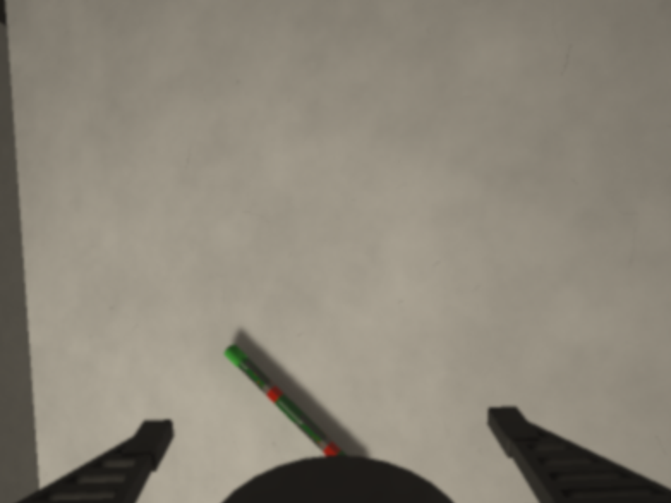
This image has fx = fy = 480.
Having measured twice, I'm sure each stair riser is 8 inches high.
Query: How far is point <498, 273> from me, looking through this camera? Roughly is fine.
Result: 11 inches.
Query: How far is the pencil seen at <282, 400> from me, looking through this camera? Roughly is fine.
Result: 12 inches.
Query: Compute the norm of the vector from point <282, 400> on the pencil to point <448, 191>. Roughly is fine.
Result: 7 inches.
